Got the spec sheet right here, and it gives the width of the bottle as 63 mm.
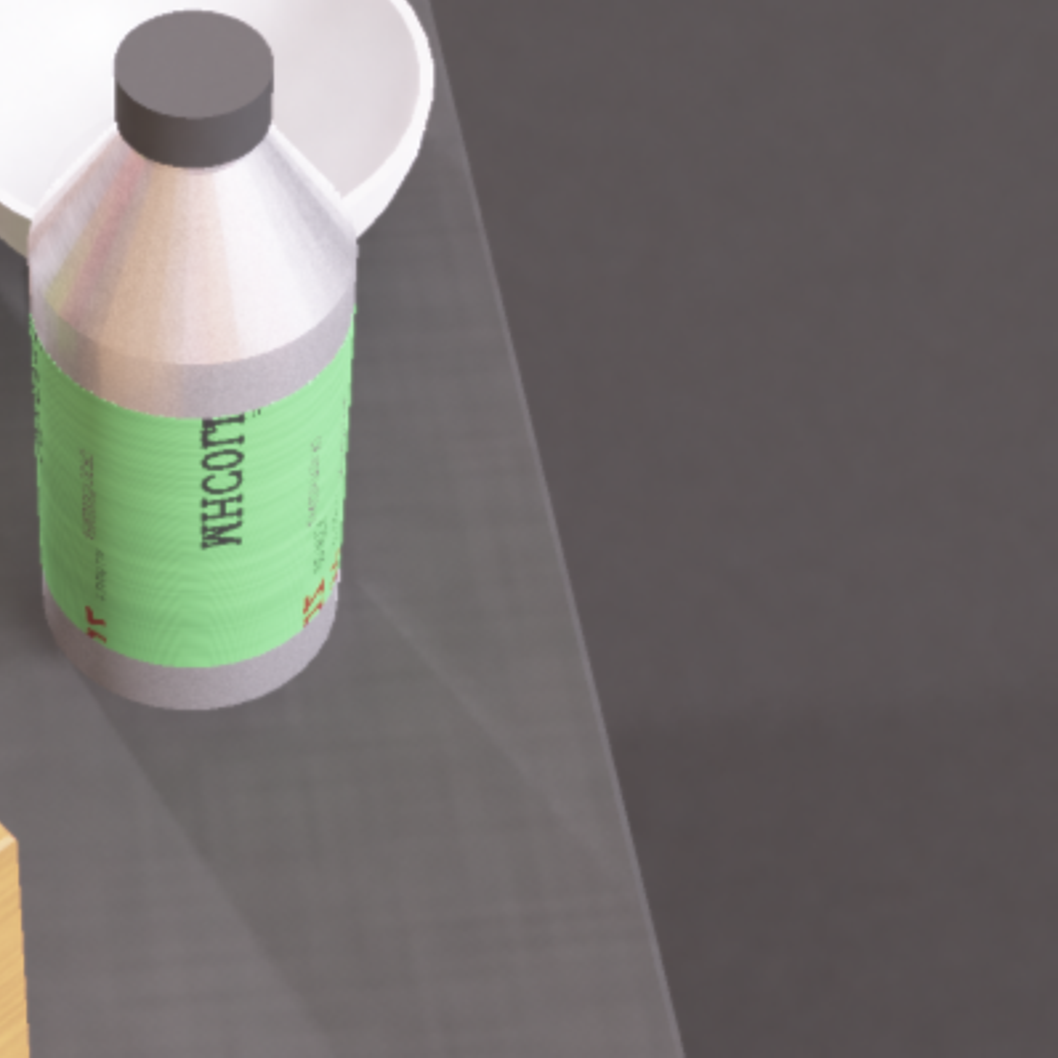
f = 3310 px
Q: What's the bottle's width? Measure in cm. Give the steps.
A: True size ≈ 6.3 cm (your figure)
There's nothing to calculate: the width is 6.3 cm.
